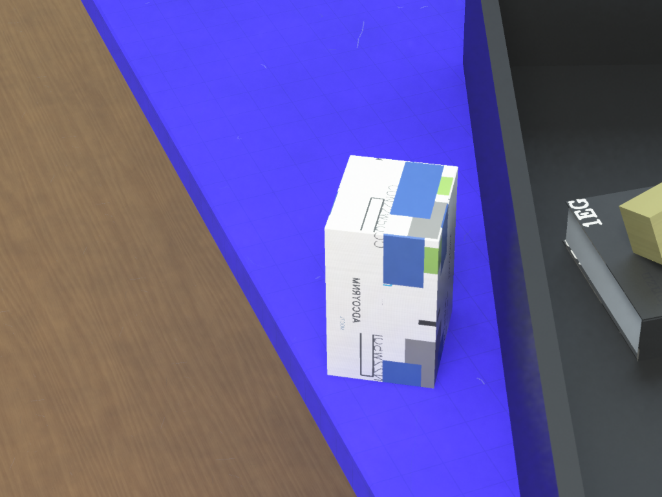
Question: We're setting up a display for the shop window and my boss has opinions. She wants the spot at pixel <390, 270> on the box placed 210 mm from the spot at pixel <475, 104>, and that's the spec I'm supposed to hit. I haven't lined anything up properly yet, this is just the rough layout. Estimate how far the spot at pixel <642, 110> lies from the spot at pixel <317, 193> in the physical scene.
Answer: 259 mm

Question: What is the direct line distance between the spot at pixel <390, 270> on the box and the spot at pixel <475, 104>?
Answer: 270 mm

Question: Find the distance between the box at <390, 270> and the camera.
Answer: 964 mm

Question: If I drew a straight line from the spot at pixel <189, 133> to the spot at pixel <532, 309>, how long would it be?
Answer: 427 mm

